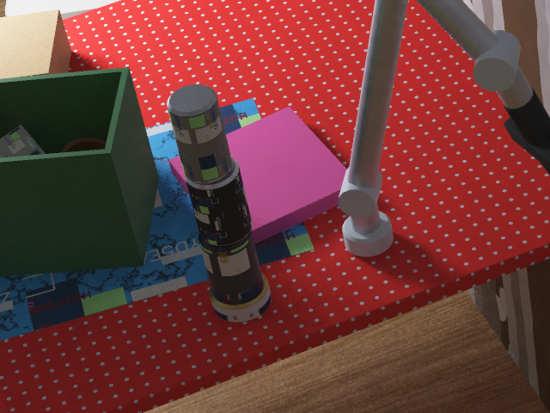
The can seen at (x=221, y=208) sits 2.35 m from the camera.
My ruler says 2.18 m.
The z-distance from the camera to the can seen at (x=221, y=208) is 2.18 m.
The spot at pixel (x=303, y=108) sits 2.63 m from the camera.
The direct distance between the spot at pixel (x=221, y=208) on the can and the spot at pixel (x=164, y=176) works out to 0.4 m.
